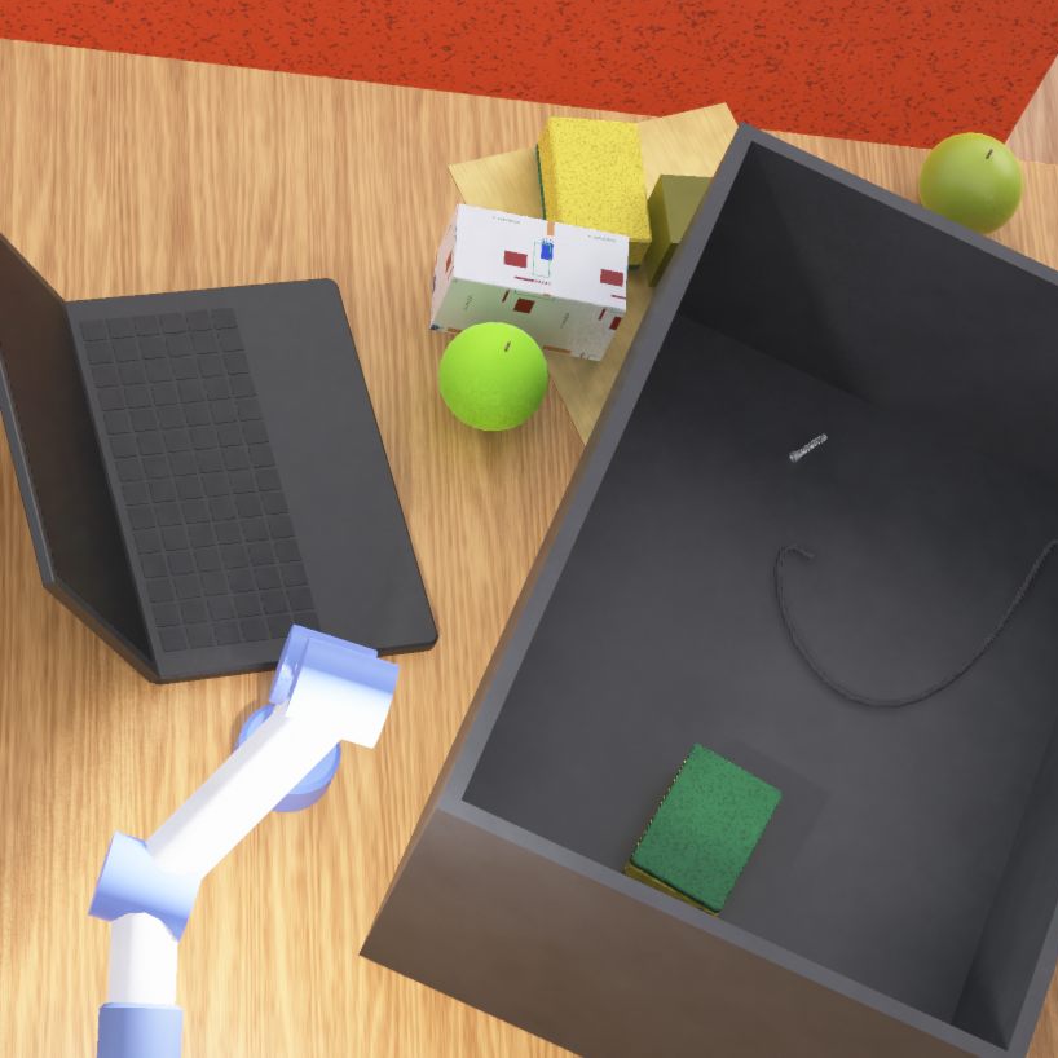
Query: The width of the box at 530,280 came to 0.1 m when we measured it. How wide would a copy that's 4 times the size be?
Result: 0.4 m
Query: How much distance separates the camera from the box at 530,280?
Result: about 3.85 m
